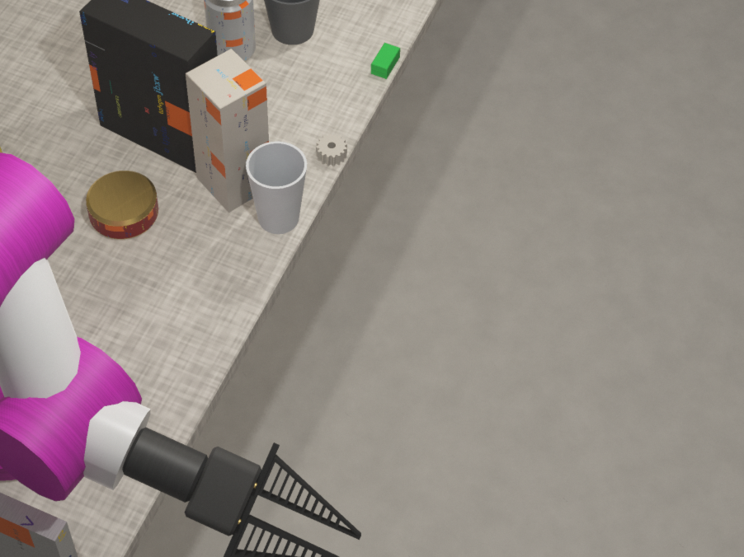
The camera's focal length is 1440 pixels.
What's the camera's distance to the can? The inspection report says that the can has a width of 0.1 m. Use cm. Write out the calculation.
Actual span ≈ 10.0 cm (from the question)
Edge pixels: (87, 204), (157, 204)
Apparent span = 157 − 87 = 70 px
Distance from the camera = focal length × actual span ÷ apparent span = 1440 × 10.0 ÷ 70 = 205.7 cm
